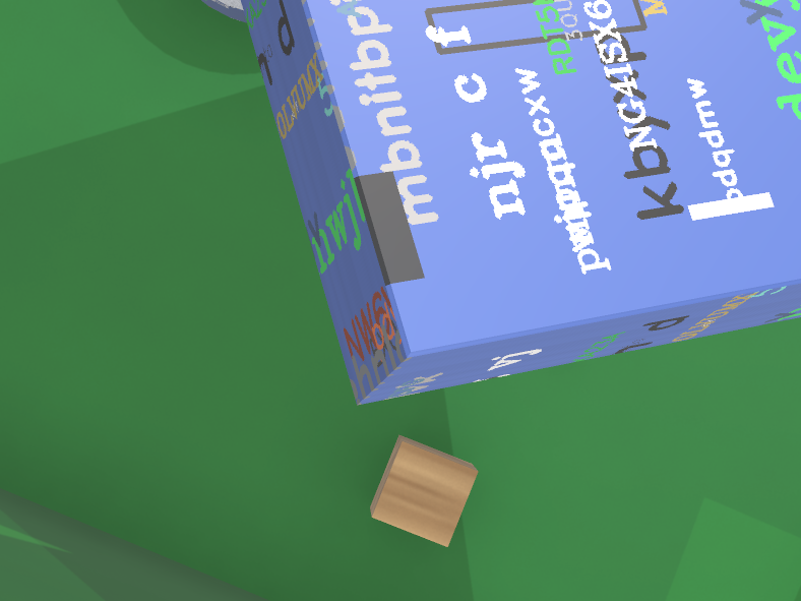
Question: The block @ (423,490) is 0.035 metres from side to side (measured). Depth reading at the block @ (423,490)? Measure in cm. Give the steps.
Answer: Physical size ≈ 3.5 cm (as stated)
Opposite edges: (384, 475), (464, 507)
Size in pixels = √((464 - 384)² + (507 - 475)²) = 86 px
Focal length ≈ 1800 px
Distance = focal length × physical size / size in pixels = 1800 × 3.5 / 86 = 73.3 cm
